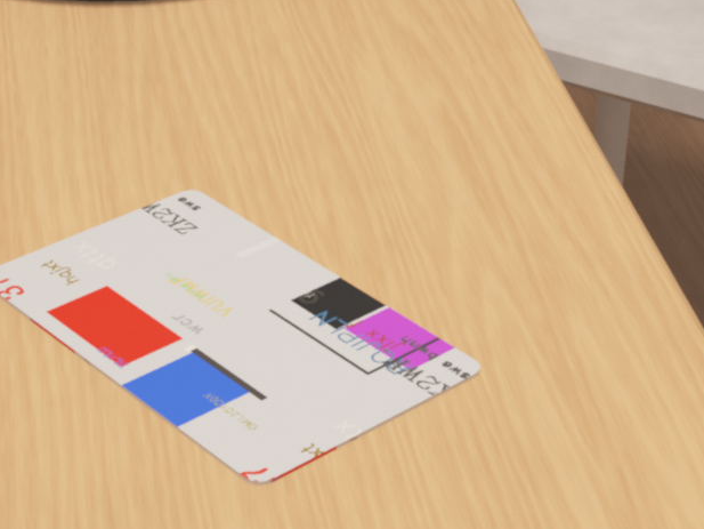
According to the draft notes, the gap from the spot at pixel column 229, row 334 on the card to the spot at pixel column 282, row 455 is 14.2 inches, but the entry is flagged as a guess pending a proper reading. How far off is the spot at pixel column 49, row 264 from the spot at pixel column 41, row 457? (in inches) 2.4 inches
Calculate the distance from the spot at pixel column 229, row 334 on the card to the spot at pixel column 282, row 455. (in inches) 1.5 inches
